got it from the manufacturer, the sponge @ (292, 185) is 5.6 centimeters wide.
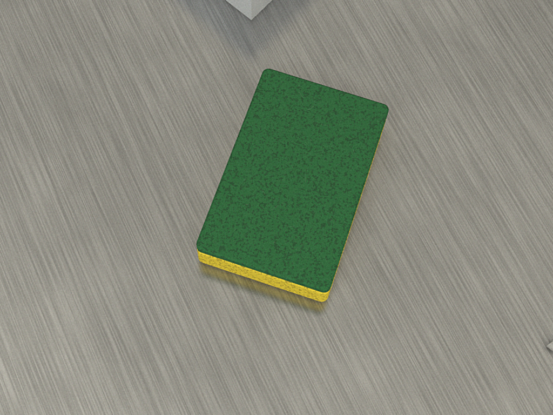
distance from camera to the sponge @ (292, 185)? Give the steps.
True span = 5.6 cm (from the question)
Endpoints: (228, 161), (358, 204)
Apparent span = √((358 − 228)² + (204 − 161)²) = 137 px
Focal length ≈ 970 px
Distance = focal length × true span / apparent span = 970 × 5.6 / 137 = 39.6 cm
